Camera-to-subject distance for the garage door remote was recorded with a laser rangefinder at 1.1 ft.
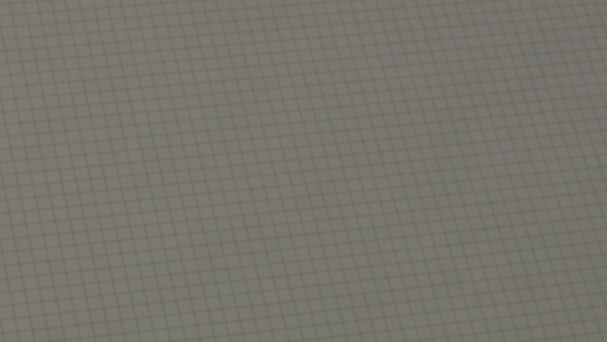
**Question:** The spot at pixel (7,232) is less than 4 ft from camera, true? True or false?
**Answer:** false

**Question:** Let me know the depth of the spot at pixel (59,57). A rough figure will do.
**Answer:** ~7 ft

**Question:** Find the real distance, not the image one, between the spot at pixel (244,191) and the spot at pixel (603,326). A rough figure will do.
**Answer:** ~1 ft

